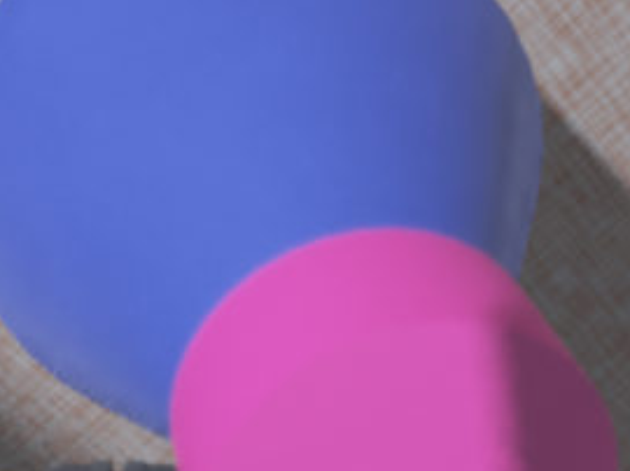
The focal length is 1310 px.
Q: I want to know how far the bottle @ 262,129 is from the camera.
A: 0.106 metres
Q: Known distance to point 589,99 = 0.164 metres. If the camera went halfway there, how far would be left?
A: 0.082 metres
